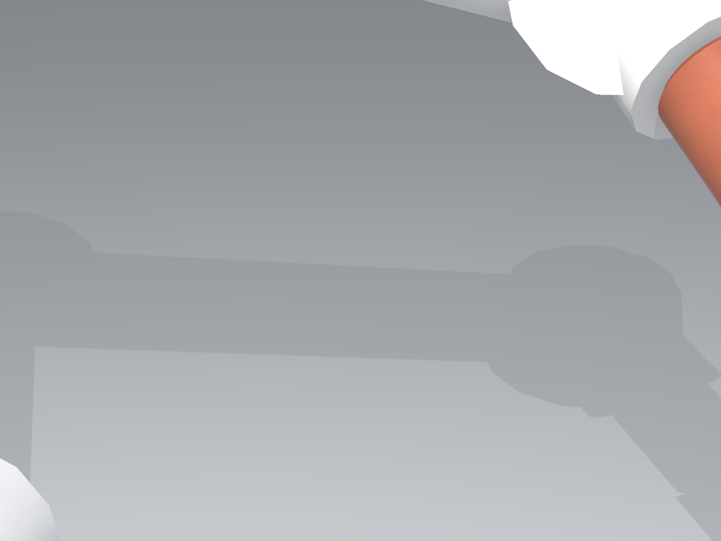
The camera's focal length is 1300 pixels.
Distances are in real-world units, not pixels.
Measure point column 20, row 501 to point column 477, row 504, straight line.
~38.8 cm
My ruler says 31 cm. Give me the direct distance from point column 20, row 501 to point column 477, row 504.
31 cm
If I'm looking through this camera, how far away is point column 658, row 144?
~159.9 cm
